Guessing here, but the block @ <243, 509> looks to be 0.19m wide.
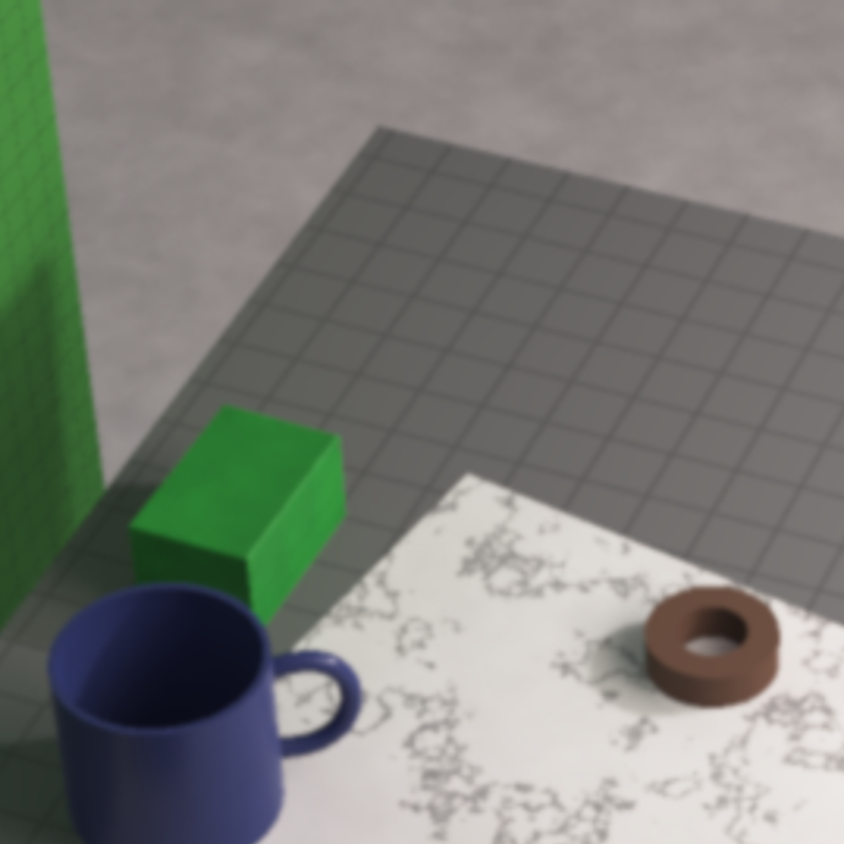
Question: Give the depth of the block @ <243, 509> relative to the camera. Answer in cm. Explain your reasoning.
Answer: Physical span ≈ 7.2 cm
Edge pixels: (176, 467), (308, 562)
Span in the image = √((308 − 176)² + (562 − 467)²) = 163 px
Focal length ≈ 4130 px
Depth = focal length × physical span ÷ span in the image = 4130 × 7.2 ÷ 163 = 182.4 cm
